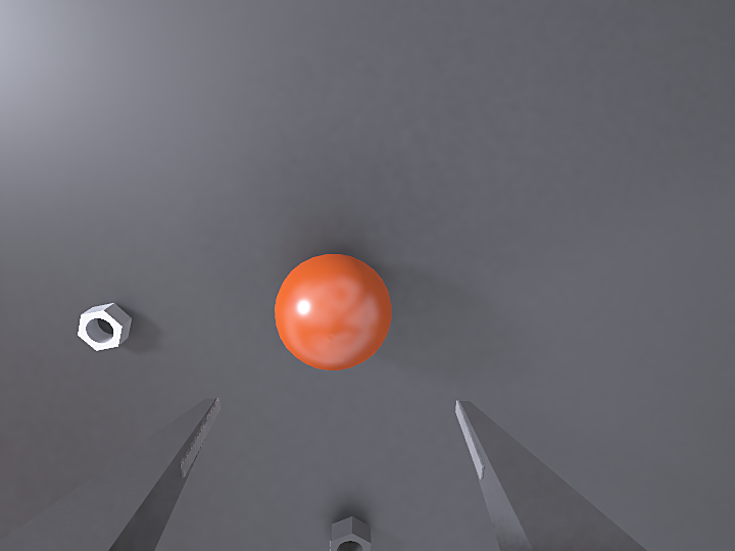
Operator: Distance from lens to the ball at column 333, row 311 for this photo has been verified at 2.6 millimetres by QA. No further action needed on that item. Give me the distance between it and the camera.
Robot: 2.6 millimetres can't be right. It looks like about 145 millimetres.
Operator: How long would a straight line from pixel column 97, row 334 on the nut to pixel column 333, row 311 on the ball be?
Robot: 109 millimetres
